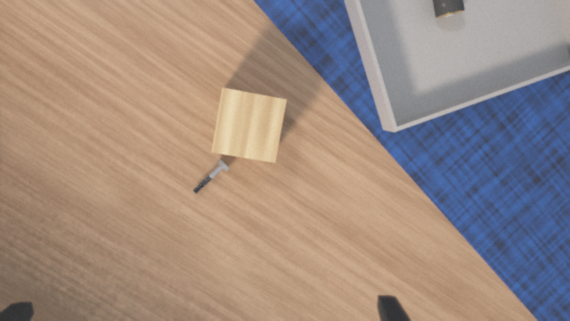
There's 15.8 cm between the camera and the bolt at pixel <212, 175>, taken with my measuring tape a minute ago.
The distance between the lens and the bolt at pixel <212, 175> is 15.8 cm.
